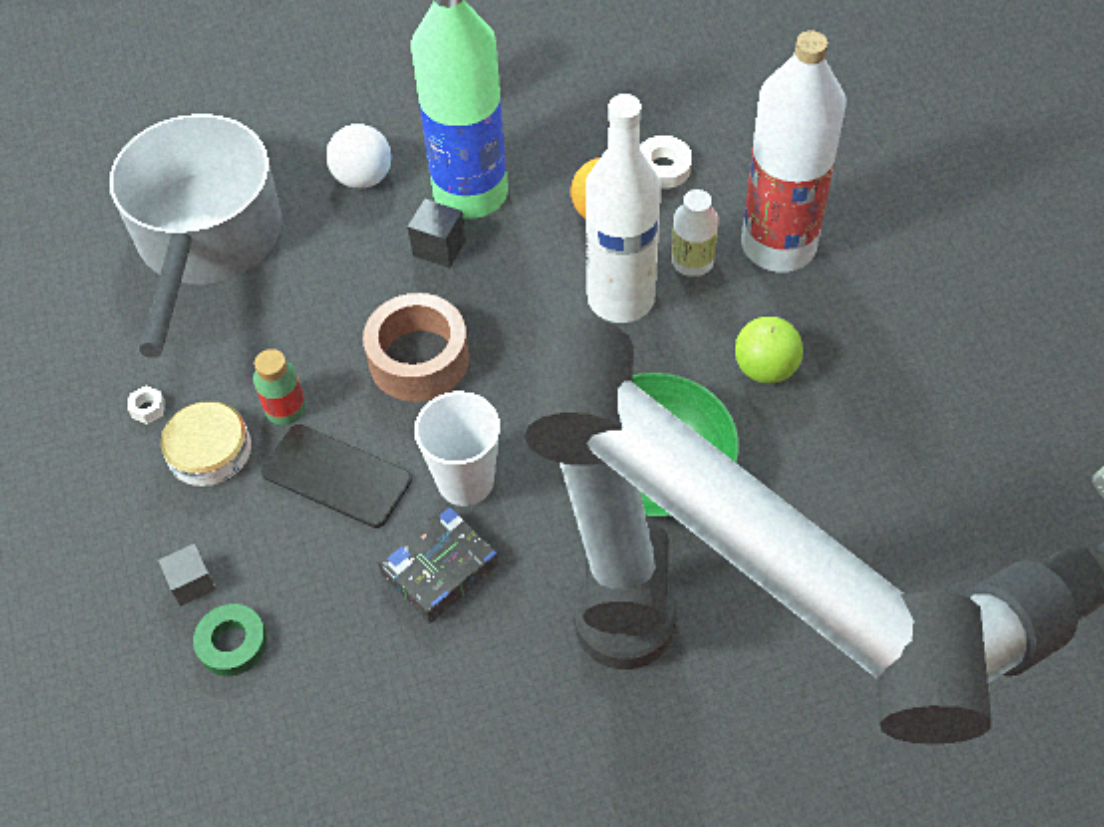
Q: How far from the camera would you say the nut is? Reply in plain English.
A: The nut sits 1.5 meters from the camera.
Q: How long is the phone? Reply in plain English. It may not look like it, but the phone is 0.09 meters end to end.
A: The overall length of the phone works out to 0.09 meters.
